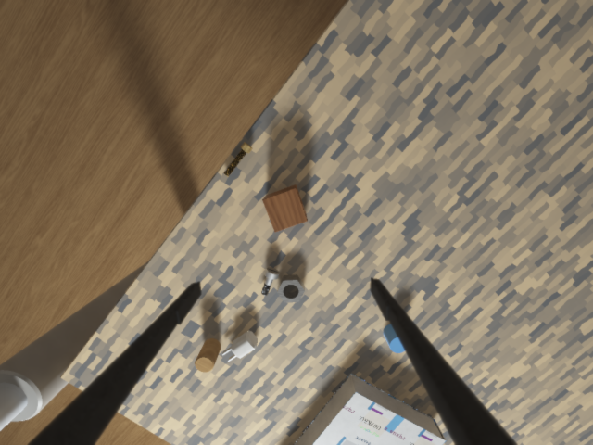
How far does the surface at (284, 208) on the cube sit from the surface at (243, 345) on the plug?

20.2 cm

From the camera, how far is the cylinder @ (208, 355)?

35.7 cm

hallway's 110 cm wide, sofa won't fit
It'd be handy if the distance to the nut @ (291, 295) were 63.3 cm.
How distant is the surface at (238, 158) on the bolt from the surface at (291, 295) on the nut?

19.1 cm

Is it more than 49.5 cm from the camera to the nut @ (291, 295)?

No

